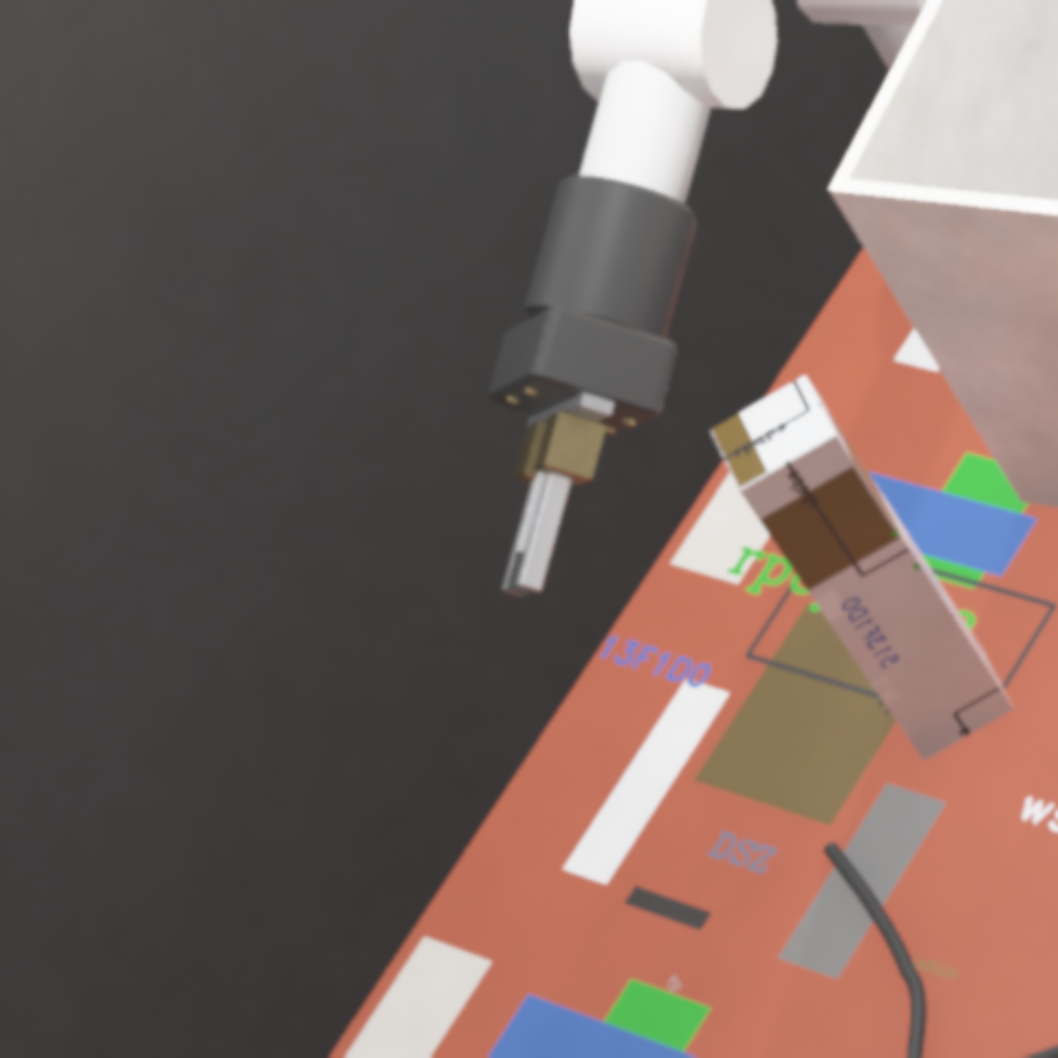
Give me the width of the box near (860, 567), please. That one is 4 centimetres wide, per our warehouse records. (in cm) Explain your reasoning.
Actual span: about 4.0 cm (given)
Answer: 4.0 cm
